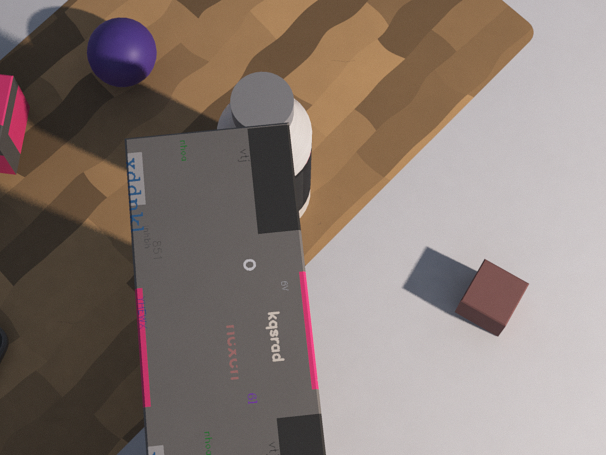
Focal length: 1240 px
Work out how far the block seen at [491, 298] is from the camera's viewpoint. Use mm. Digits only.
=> 663
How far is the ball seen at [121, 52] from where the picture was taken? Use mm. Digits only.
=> 693
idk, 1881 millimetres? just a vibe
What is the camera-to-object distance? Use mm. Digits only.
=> 693
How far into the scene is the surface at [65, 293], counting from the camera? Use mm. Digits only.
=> 691
